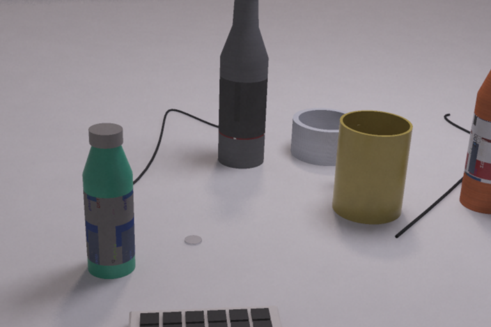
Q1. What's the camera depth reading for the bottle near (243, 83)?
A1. Around 95.3 centimetres.

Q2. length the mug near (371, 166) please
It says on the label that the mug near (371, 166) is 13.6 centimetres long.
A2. 13.6 centimetres.

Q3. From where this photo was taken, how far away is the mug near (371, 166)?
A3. 86.5 centimetres from the camera.

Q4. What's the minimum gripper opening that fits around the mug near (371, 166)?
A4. 8.1 centimetres wide.

